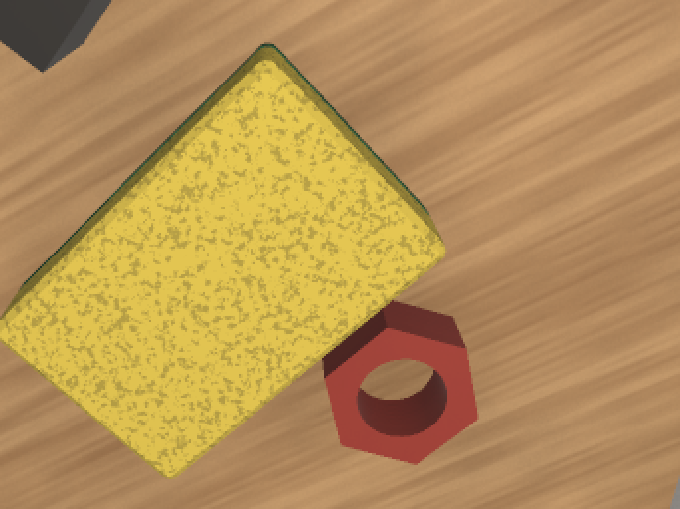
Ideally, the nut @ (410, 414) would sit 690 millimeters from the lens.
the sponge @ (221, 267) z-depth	213 millimeters
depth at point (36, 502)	270 millimeters
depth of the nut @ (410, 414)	255 millimeters
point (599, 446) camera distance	275 millimeters
